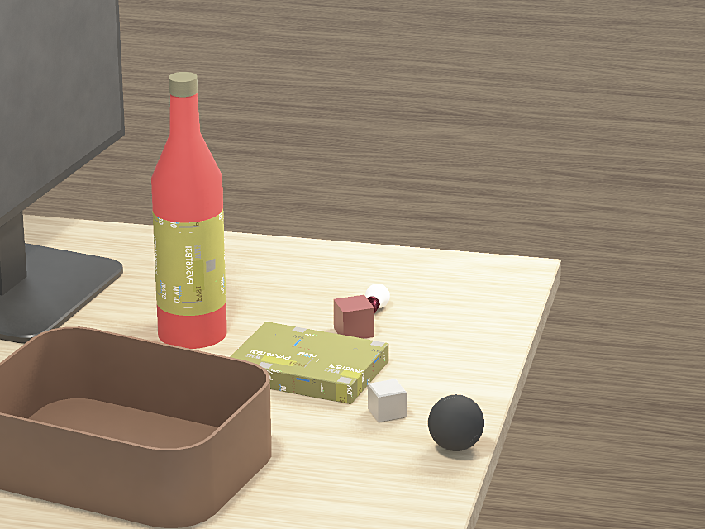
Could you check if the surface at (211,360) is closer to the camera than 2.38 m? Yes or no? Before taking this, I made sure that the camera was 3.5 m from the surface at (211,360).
no

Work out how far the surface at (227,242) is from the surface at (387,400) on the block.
0.65 m

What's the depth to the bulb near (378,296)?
3.85 m

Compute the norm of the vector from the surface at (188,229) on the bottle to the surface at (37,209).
3.71 m

